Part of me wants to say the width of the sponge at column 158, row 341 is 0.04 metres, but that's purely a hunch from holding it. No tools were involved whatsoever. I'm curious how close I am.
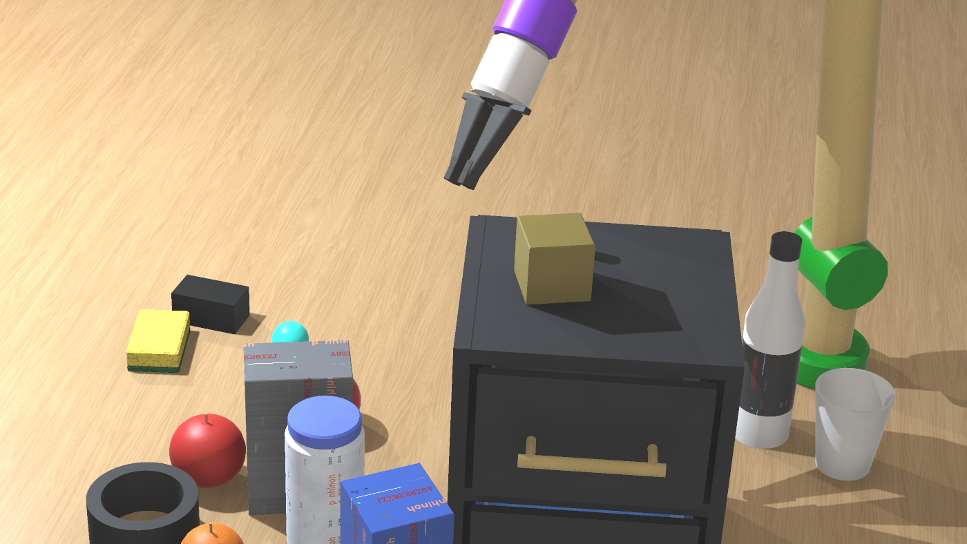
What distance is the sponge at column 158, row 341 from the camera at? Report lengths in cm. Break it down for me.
Physical size ~ 6.0 cm
Edge pixels: (129, 339), (186, 342)
Size in pixels = sqrt((186 - 129)**2 + (342 - 339)**2) = 57 px
Focal length ~ 1900 px
Distance from the camera = focal length * physical size / size in pixels = 1900 * 6.0 / 57 = 200.0 cm
